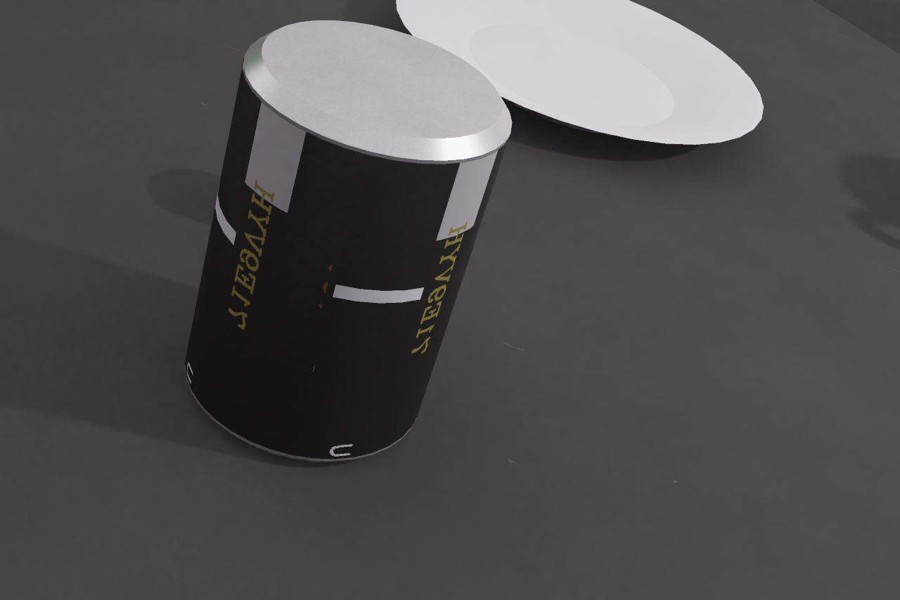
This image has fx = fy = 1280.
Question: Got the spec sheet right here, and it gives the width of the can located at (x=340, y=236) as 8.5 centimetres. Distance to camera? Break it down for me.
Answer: Real size = 8.5 cm (from the question)
Edge pixels: (212, 218), (465, 267)
Size in pixels = √((465 − 212)² + (267 − 218)²) = 258 px
Distance = focal length × real size / size in pixels = 1280 × 8.5 / 258 = 42.2 cm
